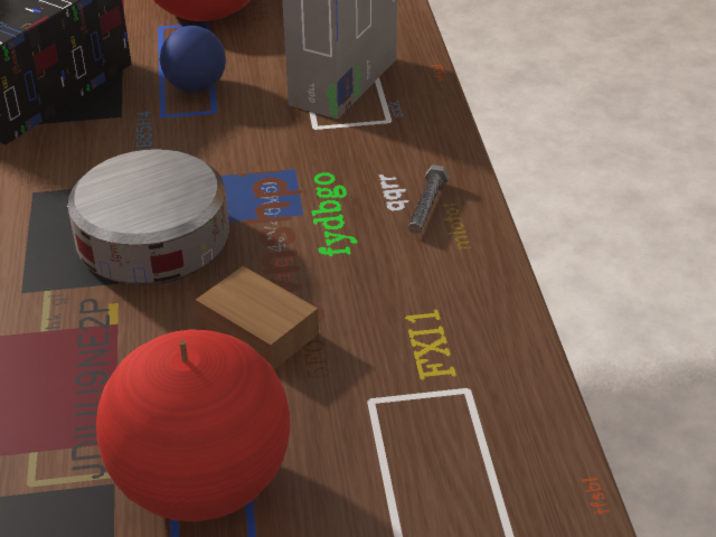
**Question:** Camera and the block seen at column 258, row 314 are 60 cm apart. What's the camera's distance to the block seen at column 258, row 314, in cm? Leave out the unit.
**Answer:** 60

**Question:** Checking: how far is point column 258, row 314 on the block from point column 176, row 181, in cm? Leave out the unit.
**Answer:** 10.3

